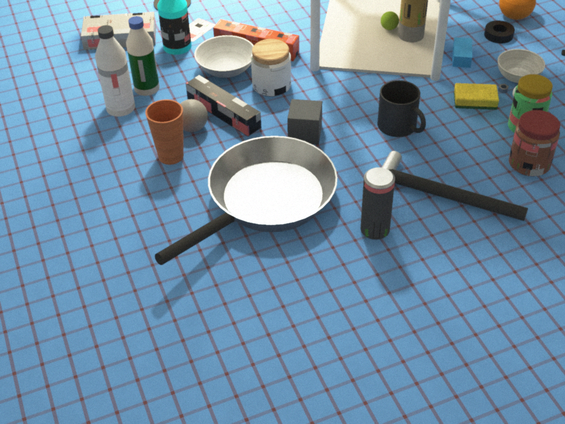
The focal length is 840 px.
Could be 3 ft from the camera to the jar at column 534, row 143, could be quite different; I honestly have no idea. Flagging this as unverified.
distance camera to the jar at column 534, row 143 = 5.1 ft.
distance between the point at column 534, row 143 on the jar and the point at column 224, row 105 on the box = 2 ft.
